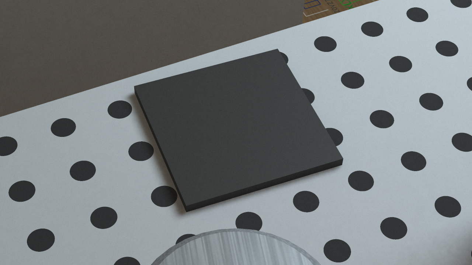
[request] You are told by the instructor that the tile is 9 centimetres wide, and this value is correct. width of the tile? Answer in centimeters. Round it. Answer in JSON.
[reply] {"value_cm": 9}
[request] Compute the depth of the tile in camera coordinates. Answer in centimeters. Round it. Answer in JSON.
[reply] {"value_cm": 48}
